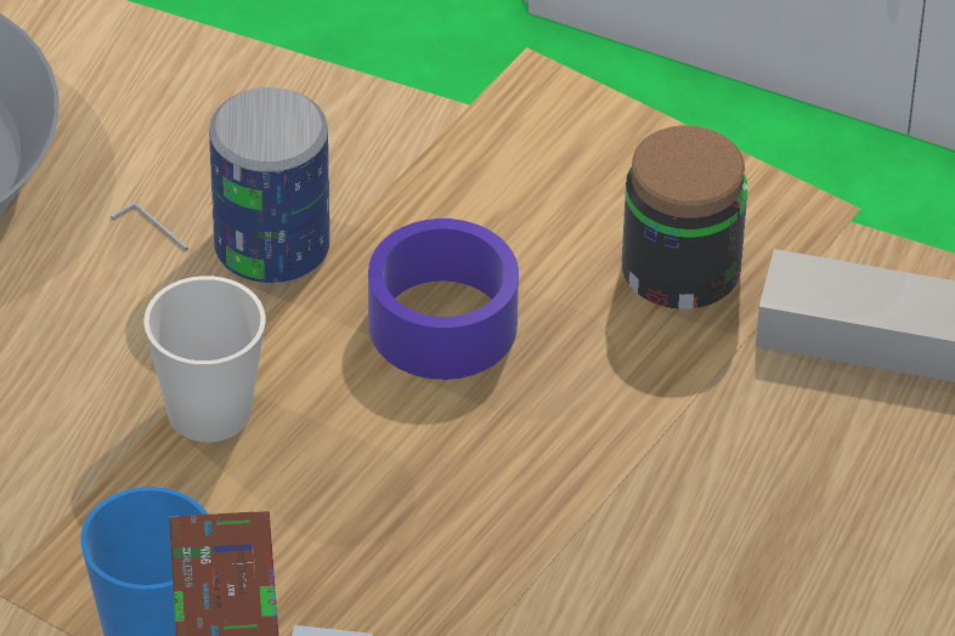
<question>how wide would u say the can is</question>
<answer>0.07 m.</answer>
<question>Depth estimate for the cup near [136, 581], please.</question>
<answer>2.64 m.</answer>
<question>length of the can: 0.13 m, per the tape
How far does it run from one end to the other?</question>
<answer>0.13 m.</answer>
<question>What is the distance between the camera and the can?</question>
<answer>2.87 m.</answer>
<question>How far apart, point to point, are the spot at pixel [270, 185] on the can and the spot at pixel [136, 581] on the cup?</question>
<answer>0.3 m.</answer>
